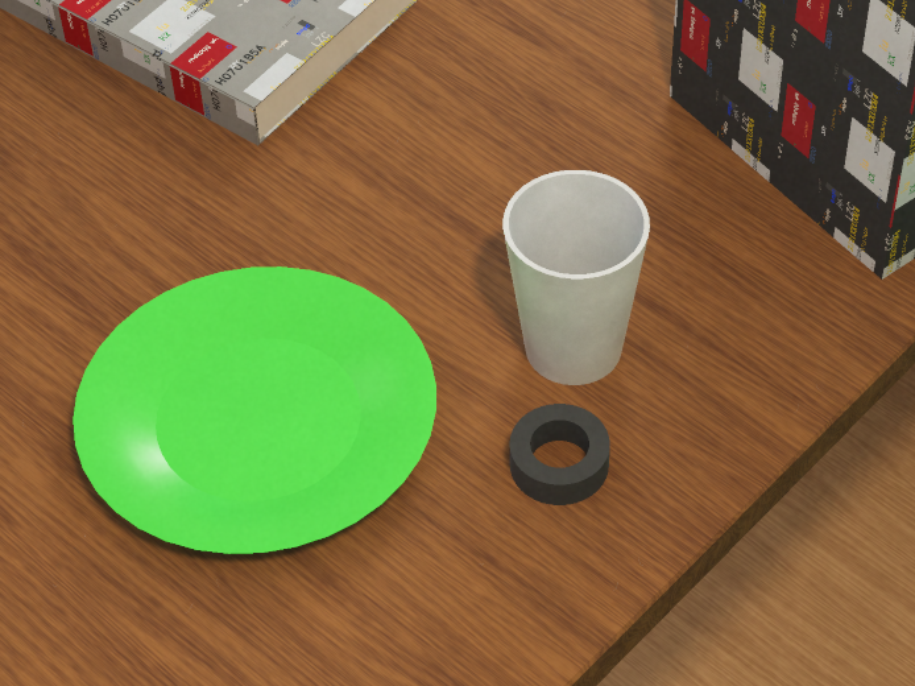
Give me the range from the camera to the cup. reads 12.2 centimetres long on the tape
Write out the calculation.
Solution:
True size = 12.2 cm (your figure)
Opposite edges: (576, 170), (576, 384)
Size in the image = 384 - 170 = 214 px
Focal length: about 2190 px
Depth = focal length * true size / size in the image = 2190 * 12.2 / 214 = 124.9 cm
